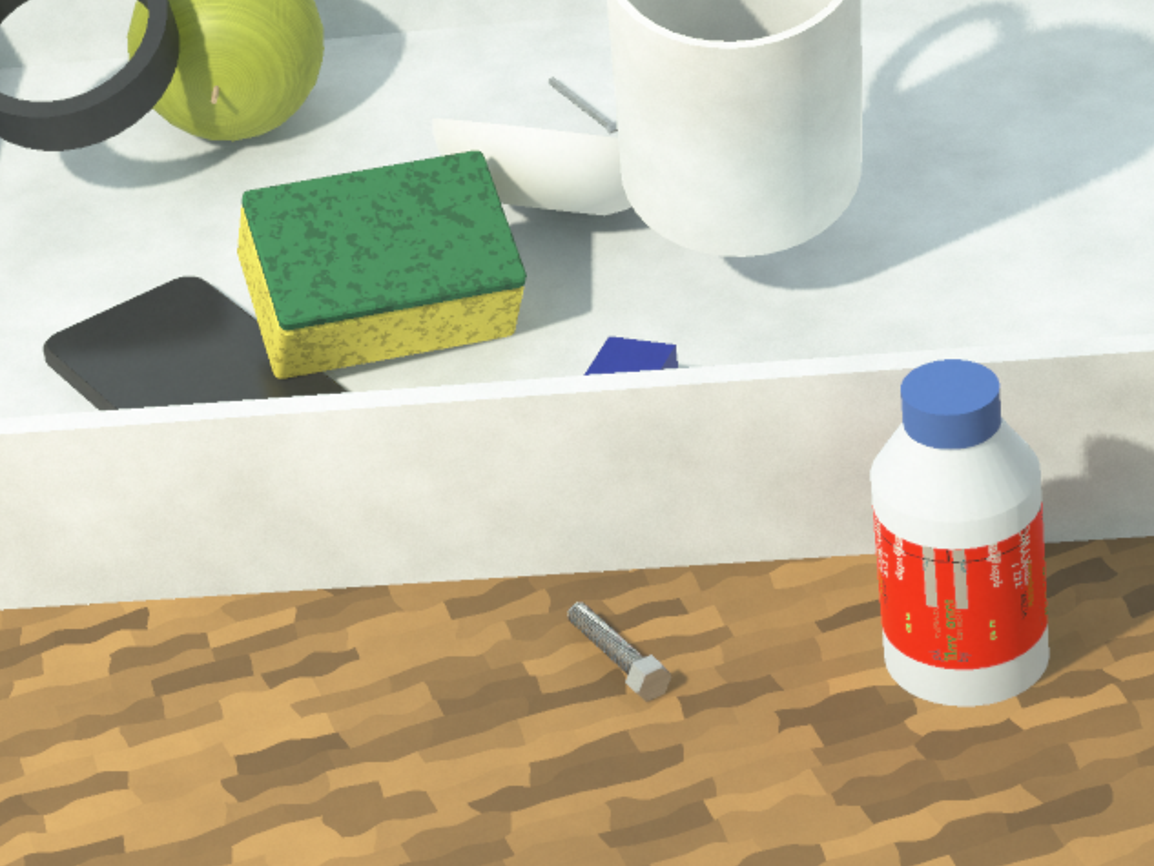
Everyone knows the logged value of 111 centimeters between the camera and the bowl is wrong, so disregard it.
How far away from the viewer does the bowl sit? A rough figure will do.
133 centimeters from the camera.
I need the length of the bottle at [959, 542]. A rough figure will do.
It's 11 centimeters long.
